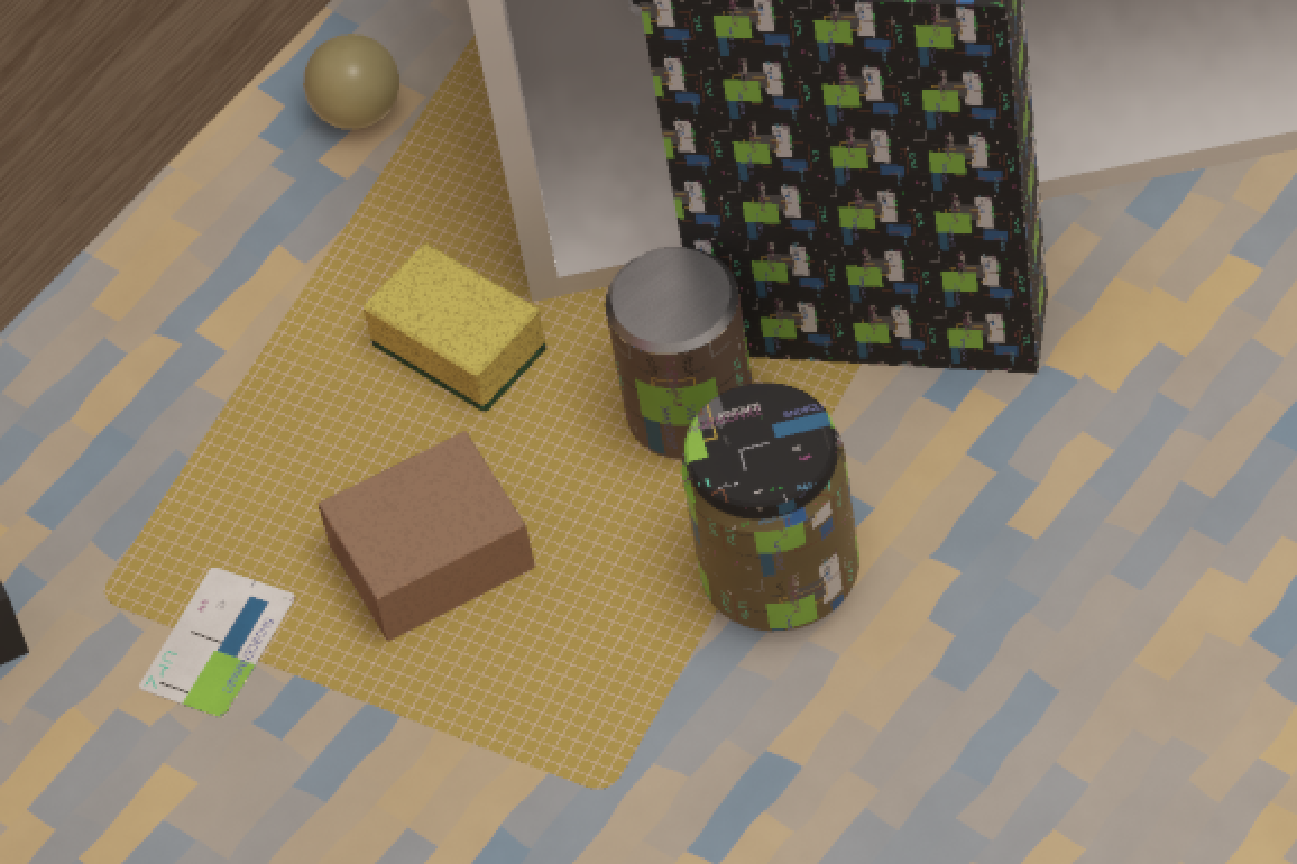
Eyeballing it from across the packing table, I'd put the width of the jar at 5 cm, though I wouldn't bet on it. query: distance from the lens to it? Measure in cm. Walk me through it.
Physical span ≈ 8.5 cm
Endpoints: (690, 518), (848, 495)
Span in the image = √((848 - 690)² + (518 - 495)²) = 160 px
Focal length ≈ 5100 px
Distance = focal length × physical span / span in the image = 5100 × 8.5 / 160 = 270.9 cm
